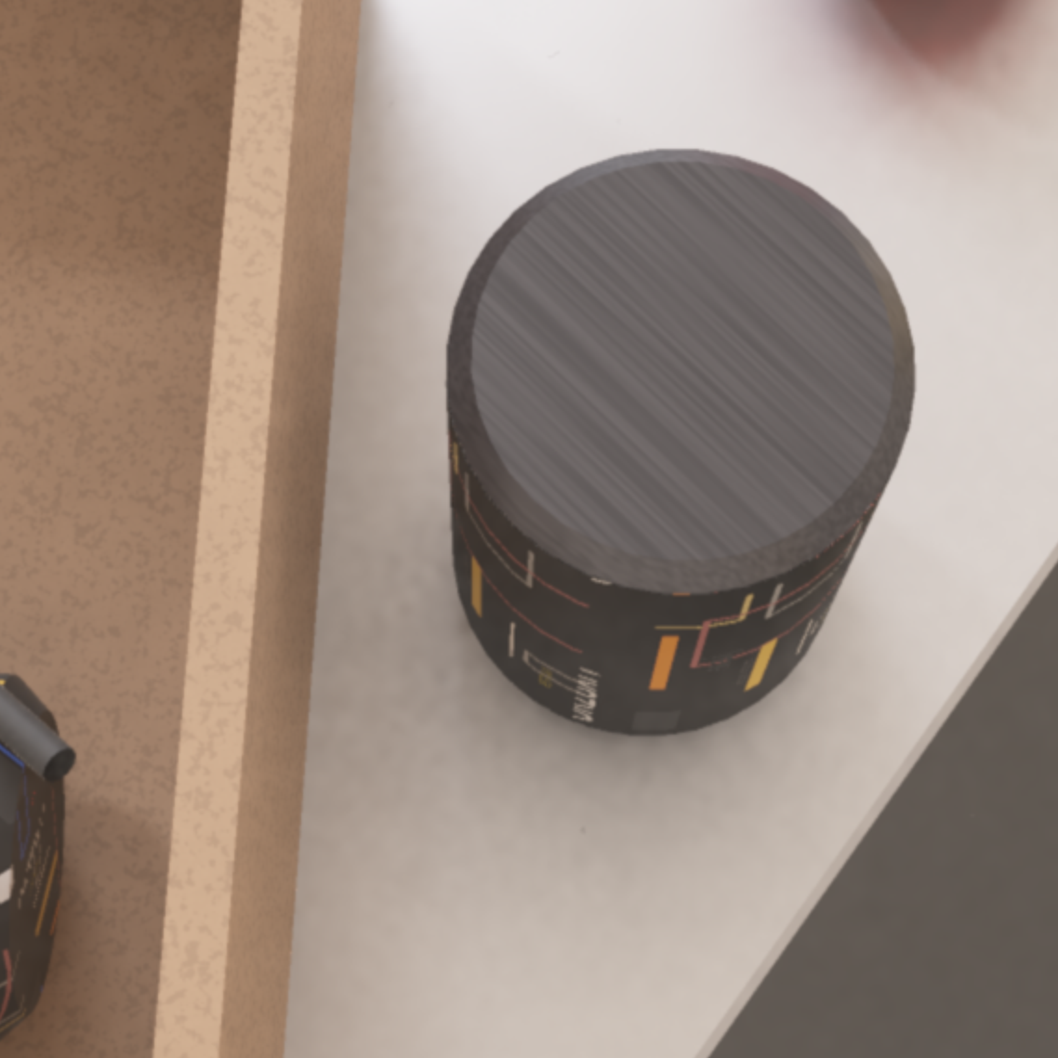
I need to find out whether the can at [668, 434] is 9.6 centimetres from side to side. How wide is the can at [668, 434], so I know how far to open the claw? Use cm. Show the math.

Depth ≈ 43.2 cm
Edges: (449, 442), (902, 442)
Size in the image = 902 - 449 = 453 px
Focal length ≈ 2770 px
Physical size = depth * size in the image / focal length = 43.2 * 453 / 2770 = 7.1 cm
